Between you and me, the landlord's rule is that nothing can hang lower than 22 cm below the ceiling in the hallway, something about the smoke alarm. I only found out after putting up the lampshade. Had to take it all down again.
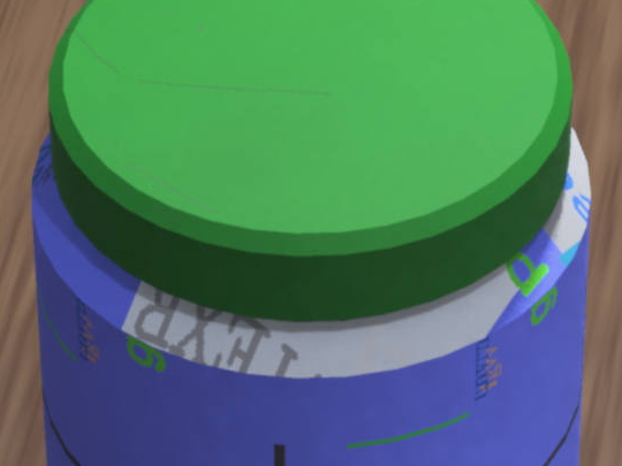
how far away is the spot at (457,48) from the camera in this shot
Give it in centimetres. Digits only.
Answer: 62.9
